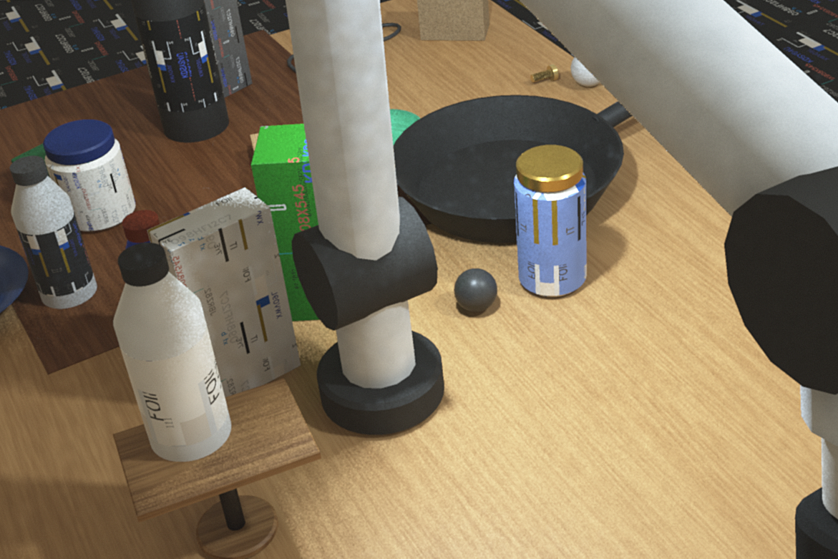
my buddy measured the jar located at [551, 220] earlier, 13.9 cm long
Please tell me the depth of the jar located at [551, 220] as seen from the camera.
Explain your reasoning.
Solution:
Physical span ≈ 13.9 cm (given)
Opposite edges: (549, 144), (550, 296)
Span in the image = sqrt((550 - 549)^2 + (296 - 144)^2) = 152 px
Focal length ≈ 1220 px
Distance from the camera = focal length * physical span / span in the image = 1220 * 13.9 / 152 = 111.6 cm
